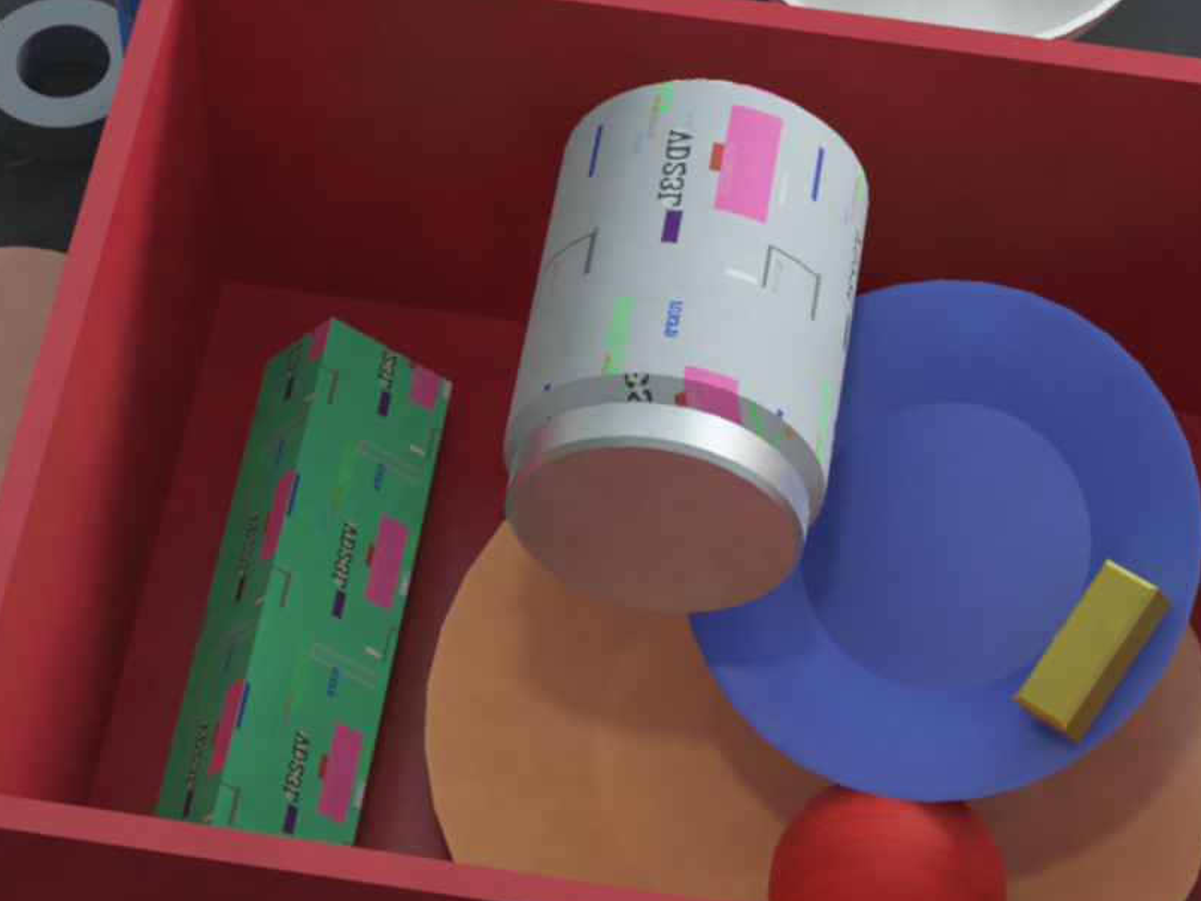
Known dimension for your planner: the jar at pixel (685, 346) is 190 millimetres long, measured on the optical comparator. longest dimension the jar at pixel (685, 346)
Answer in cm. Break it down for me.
Physical size ≈ 19.0 cm (as stated)
Answer: 19.0 cm
